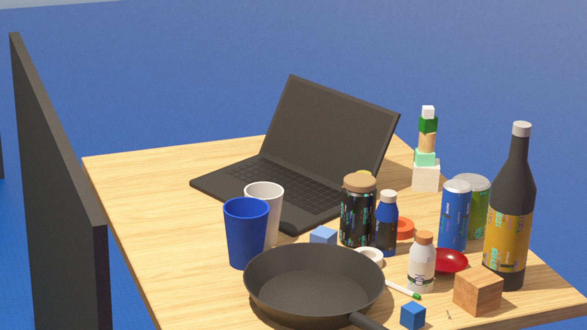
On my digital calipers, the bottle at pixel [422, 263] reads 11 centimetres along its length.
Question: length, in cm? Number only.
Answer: 11

